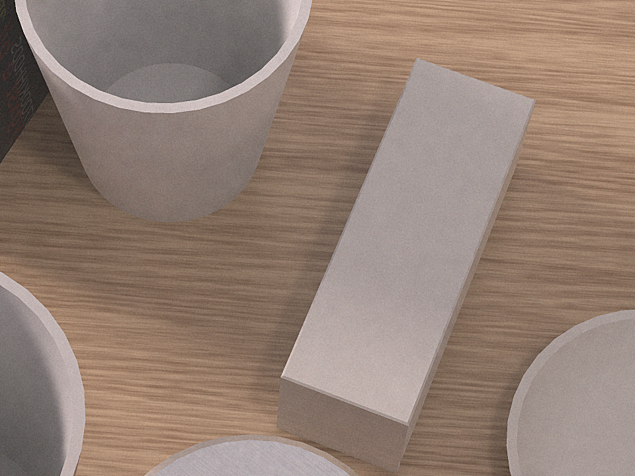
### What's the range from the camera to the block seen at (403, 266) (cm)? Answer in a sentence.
That's 58.6 cm.

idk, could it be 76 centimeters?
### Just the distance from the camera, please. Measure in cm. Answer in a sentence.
It's 58.6 cm away.

